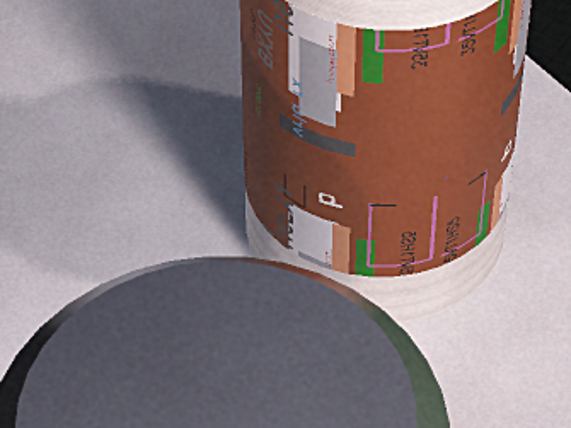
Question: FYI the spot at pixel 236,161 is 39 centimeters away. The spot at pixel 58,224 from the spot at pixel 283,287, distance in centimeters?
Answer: Approximately 16.4 cm

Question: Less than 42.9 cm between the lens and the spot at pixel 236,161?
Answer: Yes

